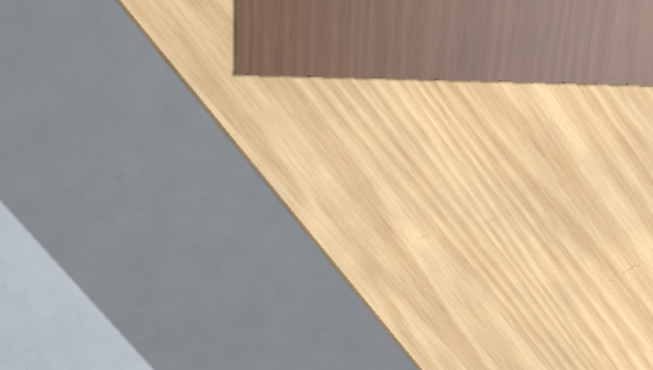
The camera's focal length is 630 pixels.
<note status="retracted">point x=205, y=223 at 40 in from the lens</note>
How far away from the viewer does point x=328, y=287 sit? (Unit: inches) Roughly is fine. approximately 43 in
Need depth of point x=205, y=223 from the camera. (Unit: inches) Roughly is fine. approximately 42 in
